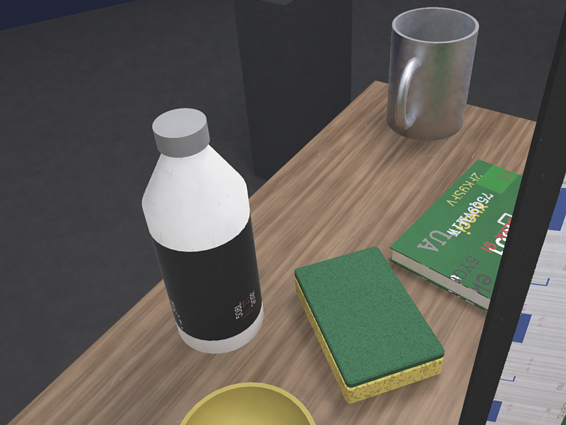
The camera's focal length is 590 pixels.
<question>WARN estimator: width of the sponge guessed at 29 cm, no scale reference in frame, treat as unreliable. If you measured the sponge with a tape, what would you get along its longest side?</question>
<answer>10.5 cm</answer>
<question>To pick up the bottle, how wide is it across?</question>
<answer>6.2 cm</answer>
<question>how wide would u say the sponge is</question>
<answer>7 cm</answer>
